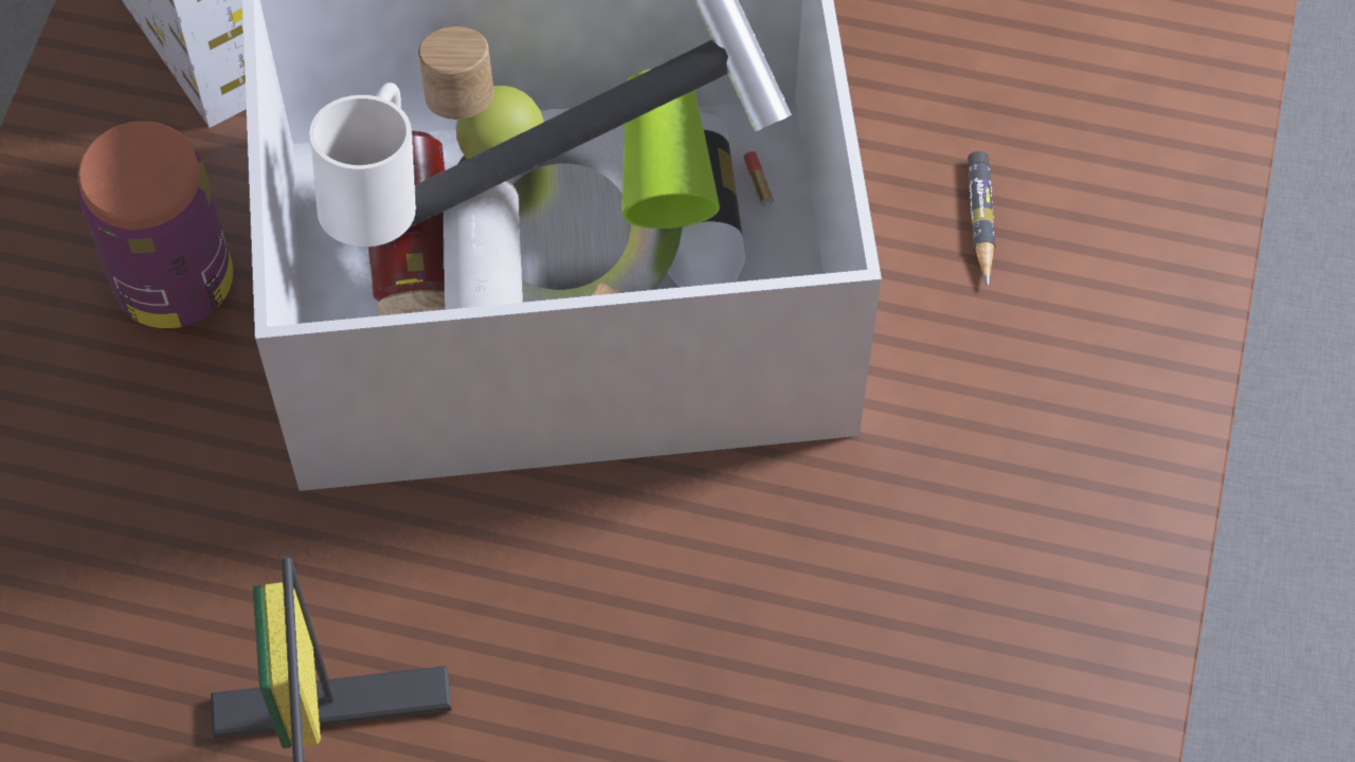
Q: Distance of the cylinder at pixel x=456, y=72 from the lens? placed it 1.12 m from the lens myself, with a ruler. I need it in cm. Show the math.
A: Depth ≈ 112.0 cm (as stated)
So the depth is 112.0 cm.
